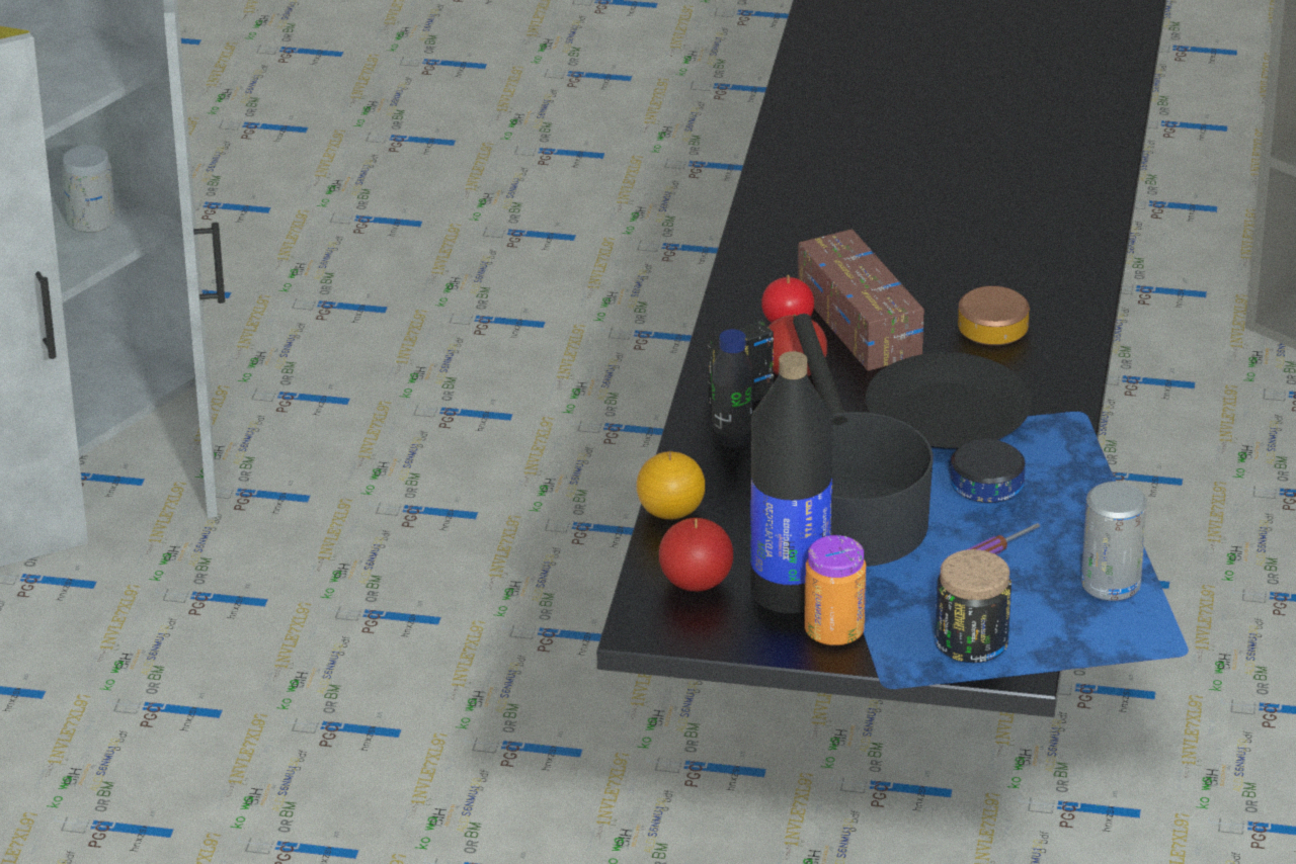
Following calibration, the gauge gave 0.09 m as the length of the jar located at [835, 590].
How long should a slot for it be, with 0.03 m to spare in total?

0.12 m.

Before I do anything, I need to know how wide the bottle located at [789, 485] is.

0.06 m.

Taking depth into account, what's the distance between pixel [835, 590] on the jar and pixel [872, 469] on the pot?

0.24 m.

